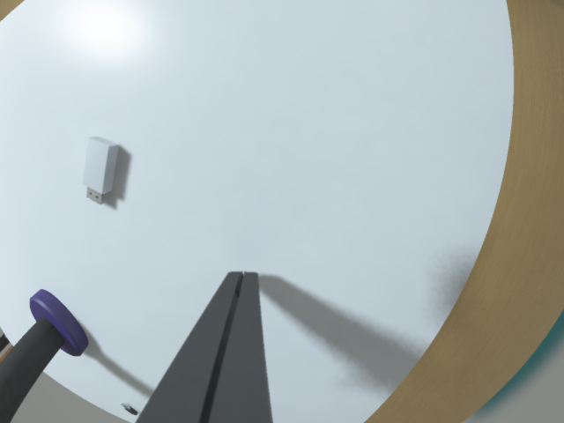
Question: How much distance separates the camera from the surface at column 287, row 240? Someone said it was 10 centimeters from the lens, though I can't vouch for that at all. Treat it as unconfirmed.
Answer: 13 centimeters

